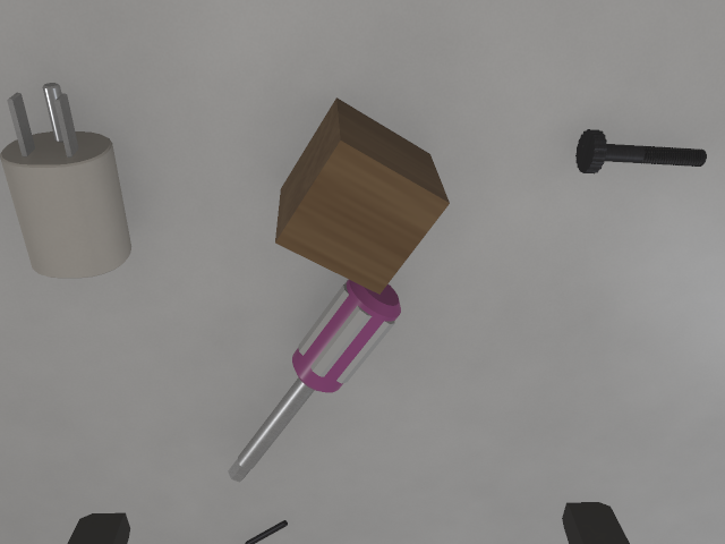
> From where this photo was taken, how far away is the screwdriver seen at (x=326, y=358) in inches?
9.1in
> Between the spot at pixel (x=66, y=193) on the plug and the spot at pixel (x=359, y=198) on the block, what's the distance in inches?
3.4in
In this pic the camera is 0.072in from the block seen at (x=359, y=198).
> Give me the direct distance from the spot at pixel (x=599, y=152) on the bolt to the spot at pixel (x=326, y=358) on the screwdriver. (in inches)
4.6in
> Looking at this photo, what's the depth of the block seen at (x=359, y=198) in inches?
That 0.072in doesn't fit this picture. I'd estimate 7.2in.
